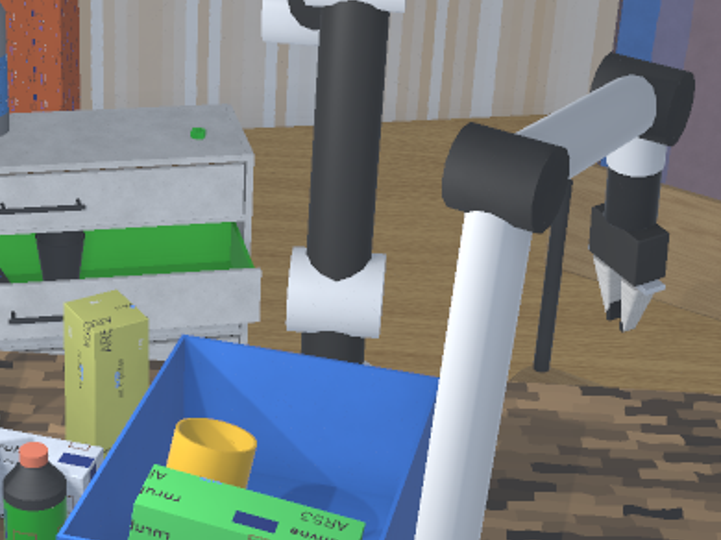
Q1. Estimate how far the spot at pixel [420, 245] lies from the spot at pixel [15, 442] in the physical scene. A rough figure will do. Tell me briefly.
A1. About 2.6 m, straight-line.

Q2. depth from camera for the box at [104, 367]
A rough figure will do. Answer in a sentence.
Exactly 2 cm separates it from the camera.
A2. Roughly 2 m. The 2 cm figure must have the wrong number or unit.

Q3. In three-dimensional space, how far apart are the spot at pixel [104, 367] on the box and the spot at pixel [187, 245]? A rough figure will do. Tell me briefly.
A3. 1.5 m or so.

